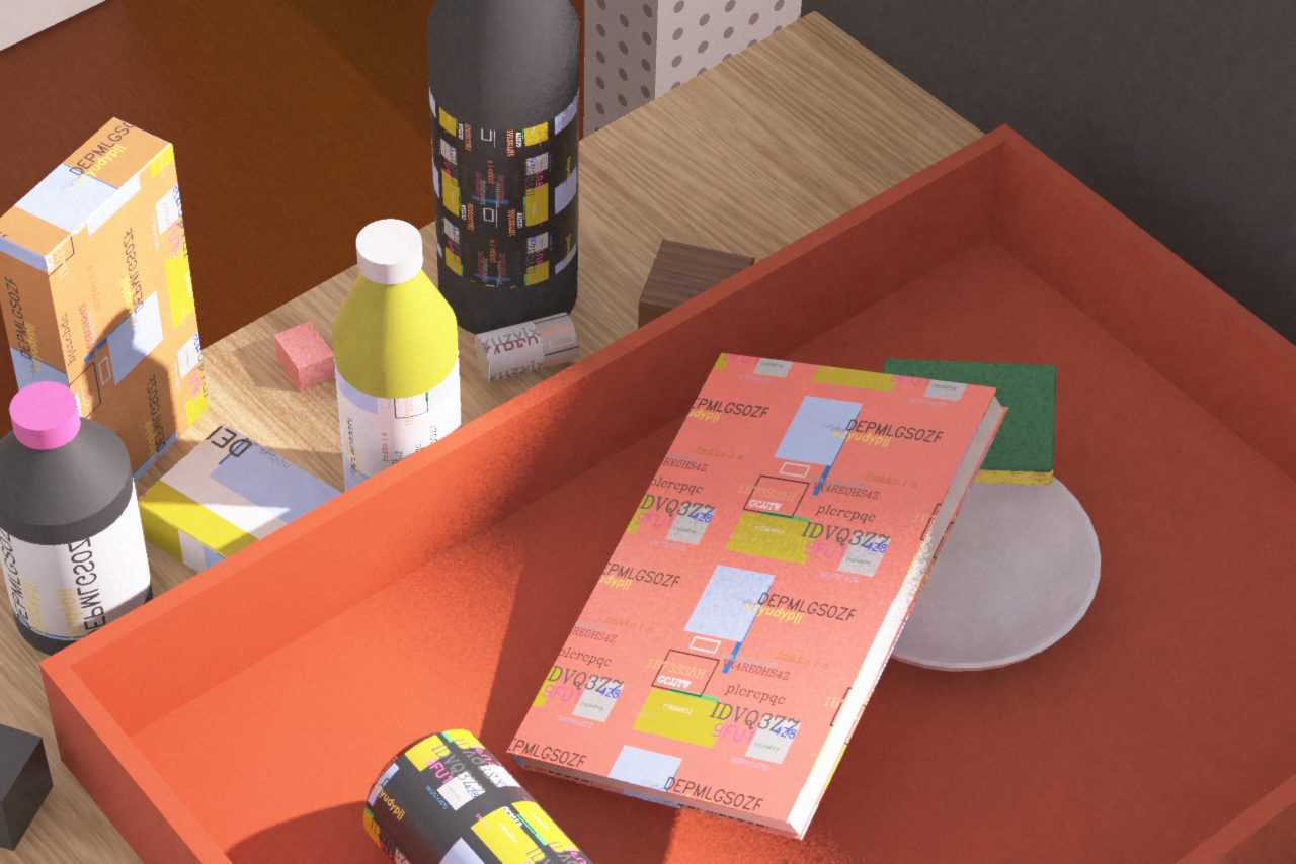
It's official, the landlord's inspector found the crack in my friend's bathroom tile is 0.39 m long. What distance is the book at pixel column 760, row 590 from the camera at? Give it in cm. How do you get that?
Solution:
Physical span ≈ 23.5 cm
Endpoints: (651, 800), (858, 370)
Span in pixels = √((858 - 651)² + (800 - 370)²) = 477 px
Focal length ≈ 2780 px
Depth = focal length × physical span / span in pixels = 2780 × 23.5 / 477 = 137.0 cm
